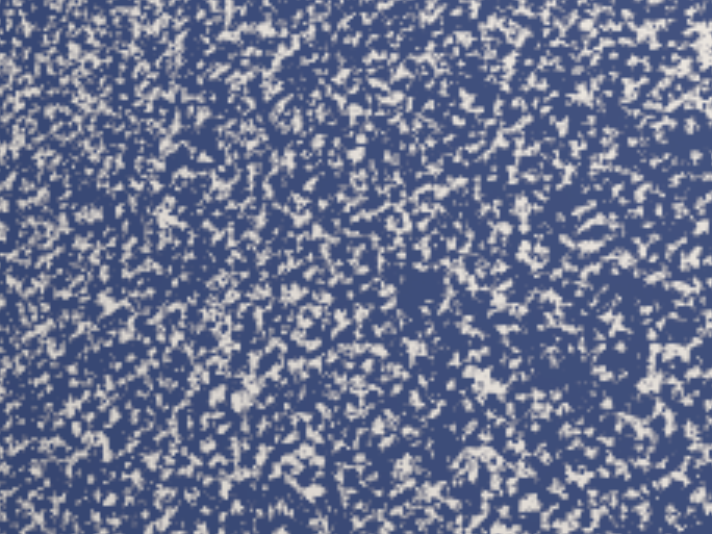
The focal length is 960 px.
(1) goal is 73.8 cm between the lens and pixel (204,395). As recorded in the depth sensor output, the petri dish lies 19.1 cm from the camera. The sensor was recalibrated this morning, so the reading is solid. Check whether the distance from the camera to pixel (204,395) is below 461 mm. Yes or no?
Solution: yes
